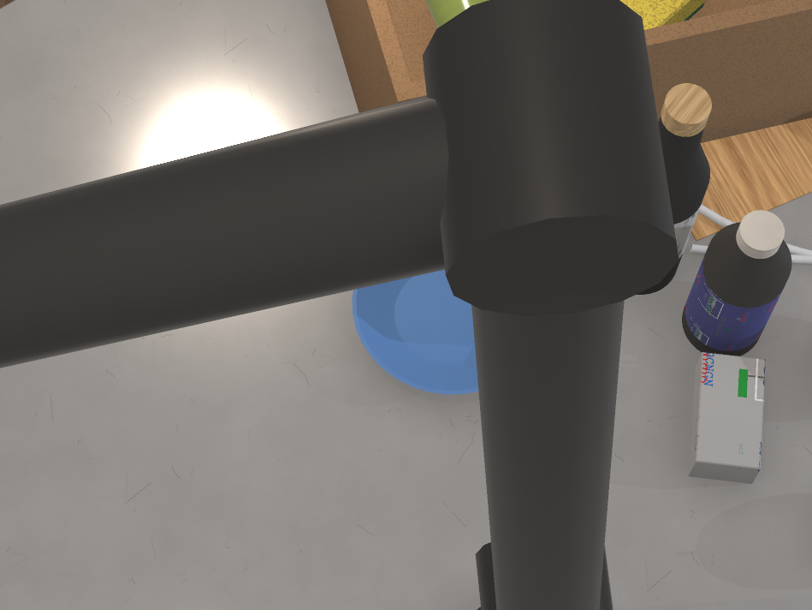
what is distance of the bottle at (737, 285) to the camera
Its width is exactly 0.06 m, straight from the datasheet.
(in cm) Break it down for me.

Physical size ≈ 6.0 cm (as stated)
Opposite edges: (700, 267), (778, 299)
Size in the image = √((778 - 700)² + (299 - 267)²) = 84 px
Focal length ≈ 2150 px
Depth = focal length × physical size / size in the image = 2150 × 6.0 / 84 = 153.6 cm
